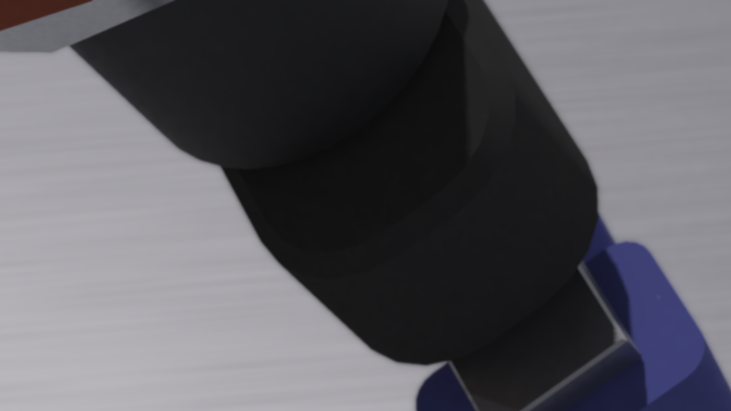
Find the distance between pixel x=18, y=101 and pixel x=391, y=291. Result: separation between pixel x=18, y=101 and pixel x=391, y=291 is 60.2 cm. The answer is 60.2 cm.
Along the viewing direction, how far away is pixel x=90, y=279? The depth is 89.6 cm.
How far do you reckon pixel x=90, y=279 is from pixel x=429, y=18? Straight line: 52.9 cm.
